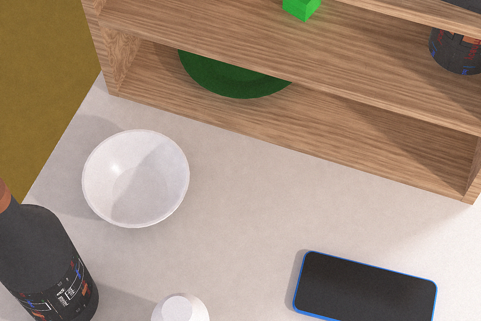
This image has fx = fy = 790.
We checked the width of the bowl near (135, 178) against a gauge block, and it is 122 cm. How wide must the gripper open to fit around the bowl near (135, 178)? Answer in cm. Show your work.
122 cm can't be right, so I'll go by the picture.
Distance from the camera ≈ 92.0 cm
Edges: (89, 155), (181, 201)
Apparent size = √((181 - 89)² + (201 - 155)²) = 103 px
Physical size = distance from the camera · apparent size / focal length = 92.0 · 103 / 790 = 12.0 cm
